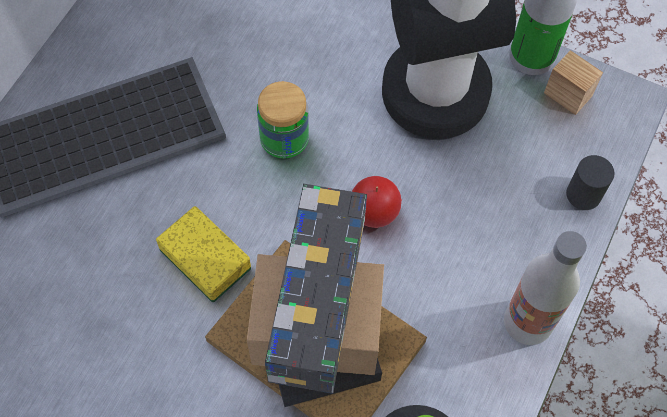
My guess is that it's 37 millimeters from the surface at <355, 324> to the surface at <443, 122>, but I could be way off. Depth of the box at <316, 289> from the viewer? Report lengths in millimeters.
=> 1004 millimeters
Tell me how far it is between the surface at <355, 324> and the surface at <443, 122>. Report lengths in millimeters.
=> 350 millimeters
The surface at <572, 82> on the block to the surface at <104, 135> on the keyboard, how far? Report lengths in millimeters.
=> 608 millimeters
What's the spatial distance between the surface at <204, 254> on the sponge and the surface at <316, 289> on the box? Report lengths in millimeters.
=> 251 millimeters
